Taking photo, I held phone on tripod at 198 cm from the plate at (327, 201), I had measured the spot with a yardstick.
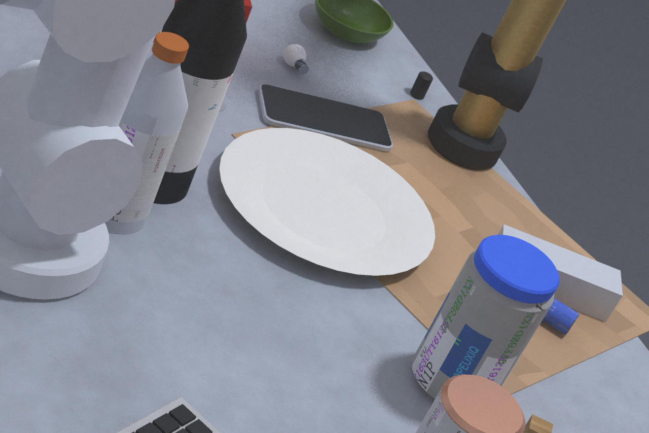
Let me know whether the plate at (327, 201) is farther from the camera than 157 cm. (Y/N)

Y

